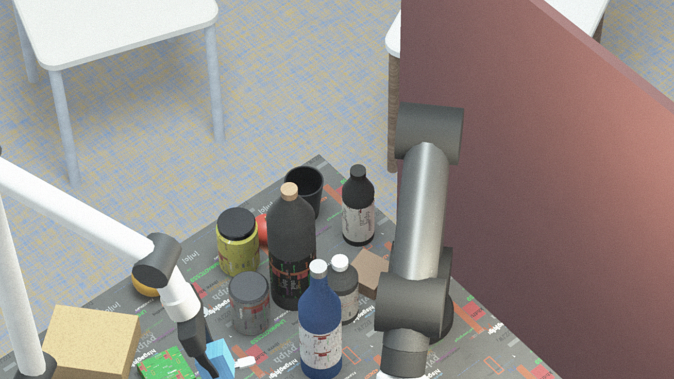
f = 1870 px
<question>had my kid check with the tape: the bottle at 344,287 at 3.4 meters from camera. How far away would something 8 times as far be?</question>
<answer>27.2 meters</answer>
